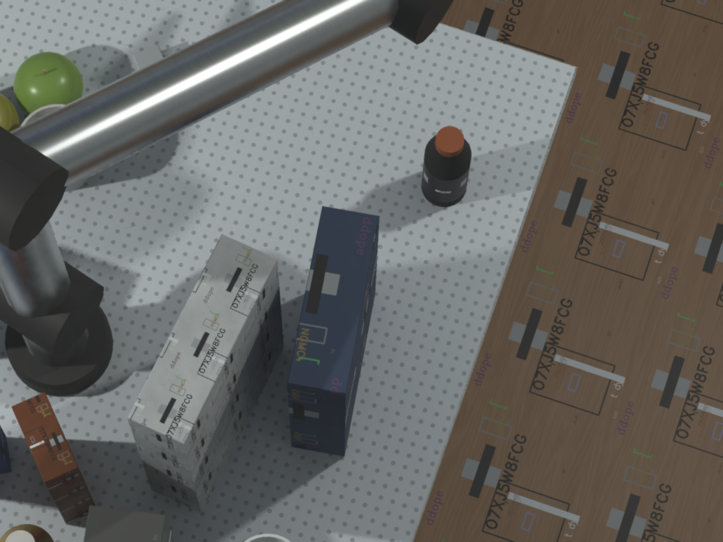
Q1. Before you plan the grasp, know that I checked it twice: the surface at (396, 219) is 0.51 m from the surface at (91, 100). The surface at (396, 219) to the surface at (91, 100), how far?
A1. 0.51 m

